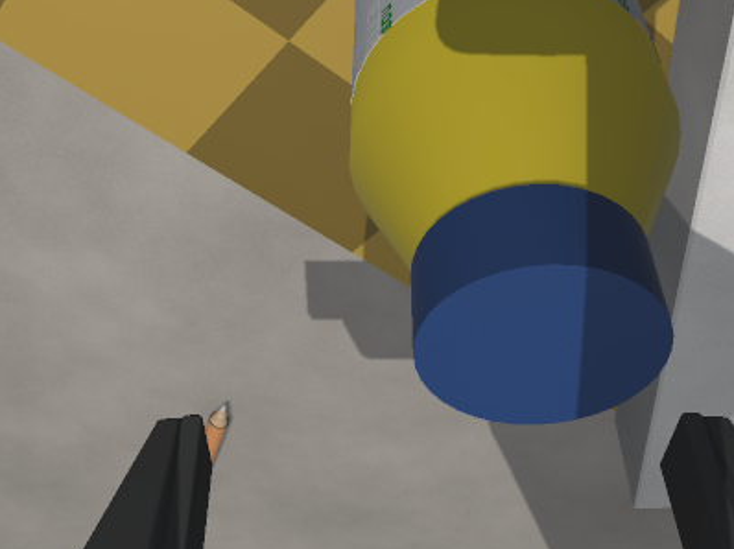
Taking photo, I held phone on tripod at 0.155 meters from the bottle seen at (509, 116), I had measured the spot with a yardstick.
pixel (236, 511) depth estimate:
0.515 meters
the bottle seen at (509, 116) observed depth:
0.155 meters
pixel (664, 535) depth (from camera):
0.523 meters
